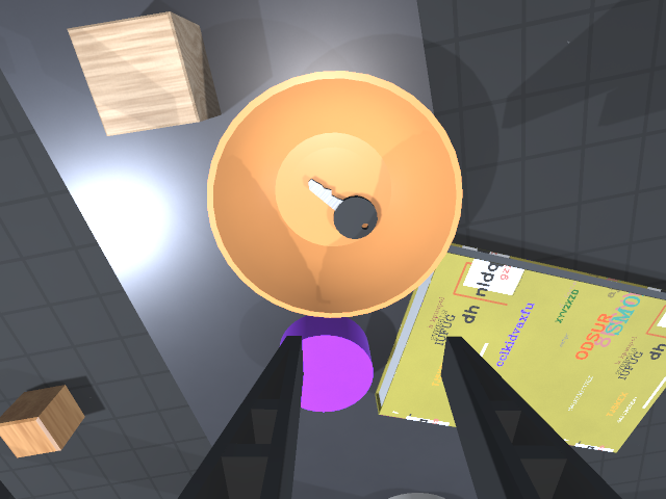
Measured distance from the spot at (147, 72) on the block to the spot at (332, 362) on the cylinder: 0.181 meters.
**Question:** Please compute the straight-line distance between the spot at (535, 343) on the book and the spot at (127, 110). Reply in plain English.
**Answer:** 0.259 meters

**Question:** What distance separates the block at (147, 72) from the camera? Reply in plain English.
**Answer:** 0.156 meters from the camera.

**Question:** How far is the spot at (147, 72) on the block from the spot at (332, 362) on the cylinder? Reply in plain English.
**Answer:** It comes to 0.181 meters.

